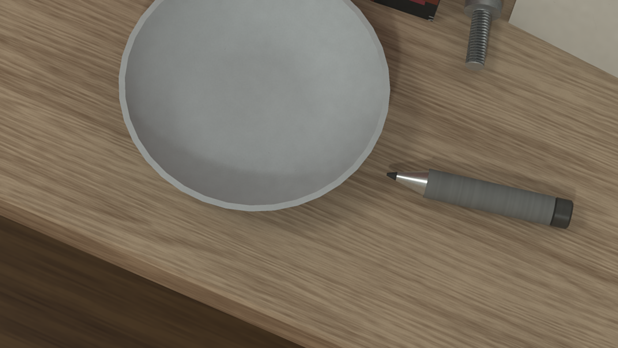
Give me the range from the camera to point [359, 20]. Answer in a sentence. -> That's 0.912 m.
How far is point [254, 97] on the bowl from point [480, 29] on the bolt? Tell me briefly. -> About 0.119 m, straight-line.
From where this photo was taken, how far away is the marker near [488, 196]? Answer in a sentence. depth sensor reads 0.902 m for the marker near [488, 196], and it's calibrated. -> That's given as 0.902 m.
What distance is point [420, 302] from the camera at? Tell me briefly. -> Depth: 0.896 m.
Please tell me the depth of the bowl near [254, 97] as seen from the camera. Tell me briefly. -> Depth: 0.925 m.
